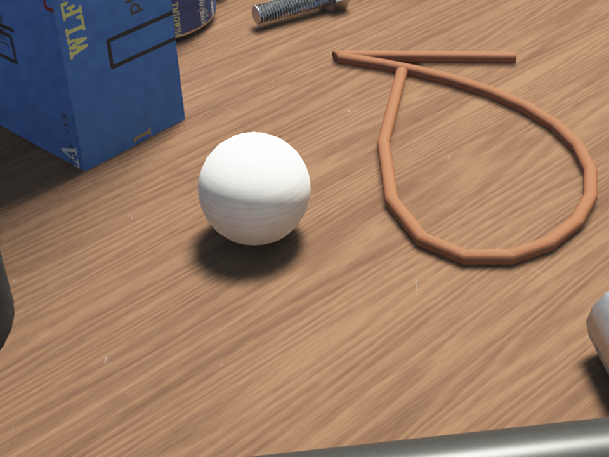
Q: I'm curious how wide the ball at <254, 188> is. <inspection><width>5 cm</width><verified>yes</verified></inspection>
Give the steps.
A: True size = 5.0 cm, as given
Answer: 5.0 cm
